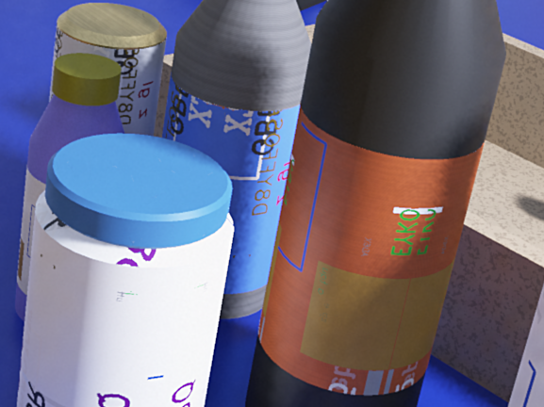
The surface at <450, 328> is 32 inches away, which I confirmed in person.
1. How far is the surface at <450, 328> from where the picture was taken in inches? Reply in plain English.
It's 32 inches.
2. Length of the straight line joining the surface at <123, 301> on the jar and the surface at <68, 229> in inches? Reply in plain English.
It comes to 1.7 inches.
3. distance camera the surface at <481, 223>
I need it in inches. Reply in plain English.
It's 31.1 inches away.
